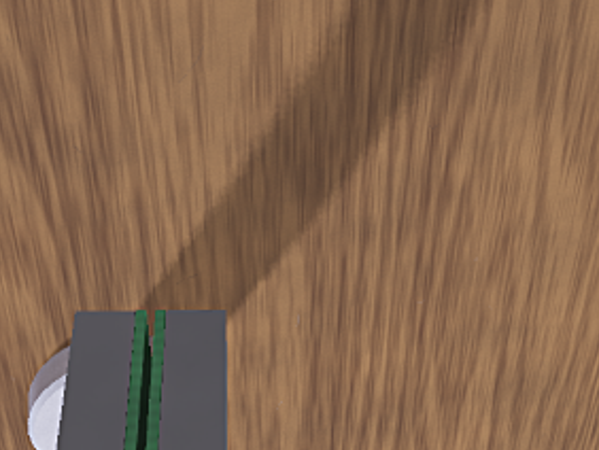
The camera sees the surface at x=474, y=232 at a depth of 51.9 cm.
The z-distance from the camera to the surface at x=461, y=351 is 57.6 cm.
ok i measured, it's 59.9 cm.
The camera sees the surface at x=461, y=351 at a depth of 59.9 cm.
